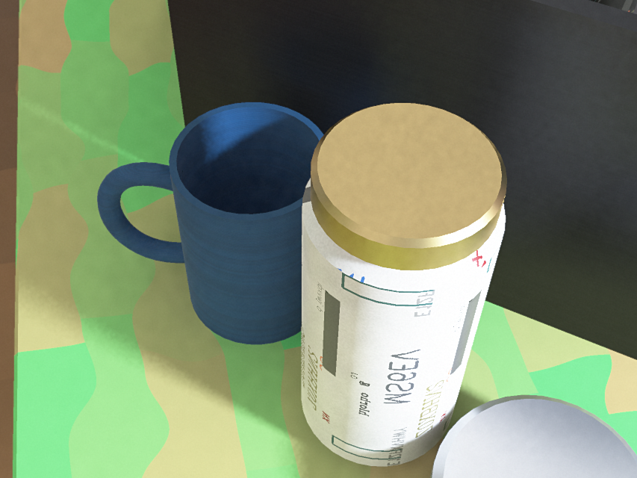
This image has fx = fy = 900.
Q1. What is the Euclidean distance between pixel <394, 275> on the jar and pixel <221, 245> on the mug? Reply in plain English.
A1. Estimated: 107 millimeters.

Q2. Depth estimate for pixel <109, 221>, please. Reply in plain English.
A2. 400 millimeters.

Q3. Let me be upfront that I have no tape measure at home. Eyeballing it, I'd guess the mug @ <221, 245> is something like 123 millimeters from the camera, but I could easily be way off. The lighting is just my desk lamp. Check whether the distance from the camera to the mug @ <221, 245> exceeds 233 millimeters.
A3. yes

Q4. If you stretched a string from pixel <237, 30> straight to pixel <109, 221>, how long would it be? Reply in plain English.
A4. Around 101 millimeters, point to point.

